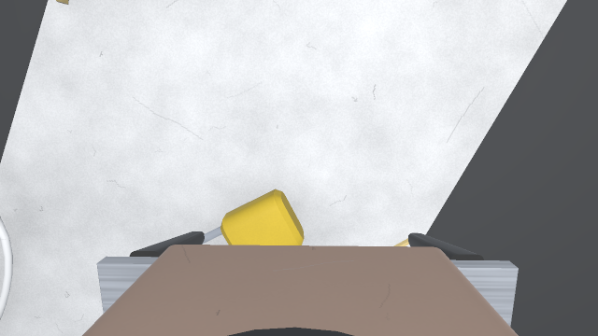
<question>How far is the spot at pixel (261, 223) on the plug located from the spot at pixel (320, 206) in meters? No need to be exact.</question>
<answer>0.04 m</answer>
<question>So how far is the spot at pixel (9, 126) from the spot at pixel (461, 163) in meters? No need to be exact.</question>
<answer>0.24 m</answer>
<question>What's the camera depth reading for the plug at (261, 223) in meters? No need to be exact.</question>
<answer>0.16 m</answer>
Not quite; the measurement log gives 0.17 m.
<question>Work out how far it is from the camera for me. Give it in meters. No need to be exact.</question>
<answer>0.17 m</answer>
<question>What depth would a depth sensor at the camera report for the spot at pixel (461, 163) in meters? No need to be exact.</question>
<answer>0.19 m</answer>
